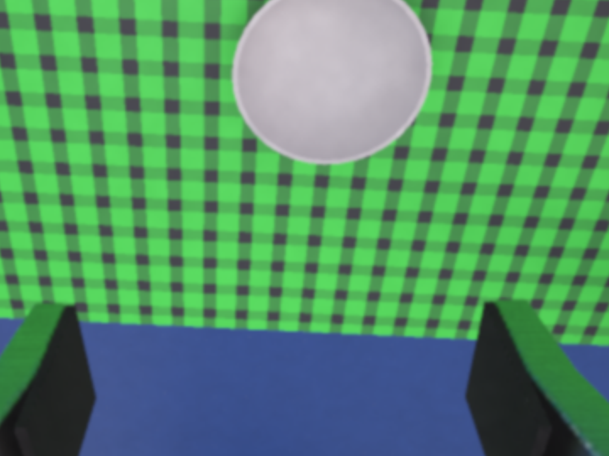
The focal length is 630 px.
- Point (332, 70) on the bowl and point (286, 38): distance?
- roughly 37 mm
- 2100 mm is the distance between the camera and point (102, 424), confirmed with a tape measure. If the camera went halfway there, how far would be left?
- 1050 mm
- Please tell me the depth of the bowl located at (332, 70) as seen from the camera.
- roughly 423 mm
